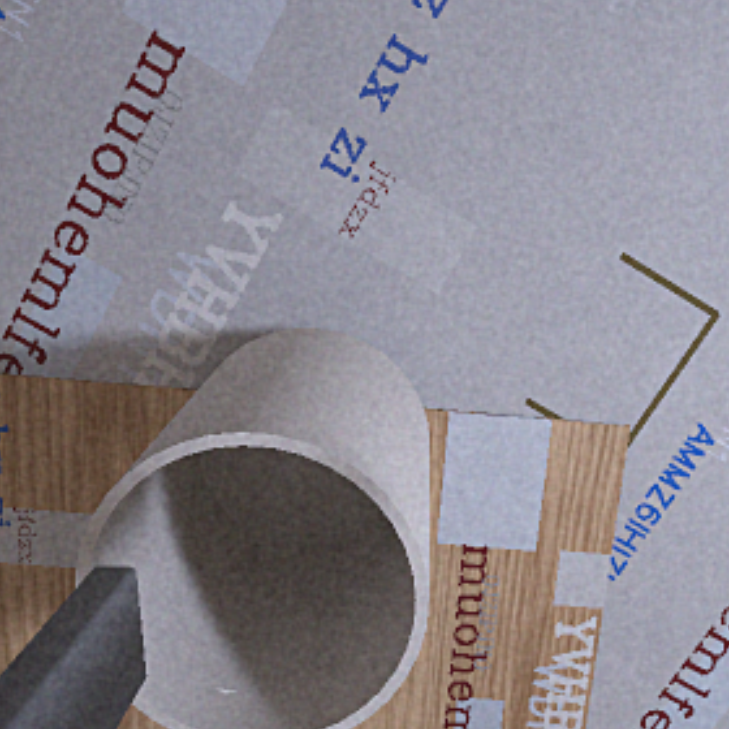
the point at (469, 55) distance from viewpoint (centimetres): 29.4
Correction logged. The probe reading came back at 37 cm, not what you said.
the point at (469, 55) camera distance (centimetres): 37
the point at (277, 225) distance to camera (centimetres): 39.1
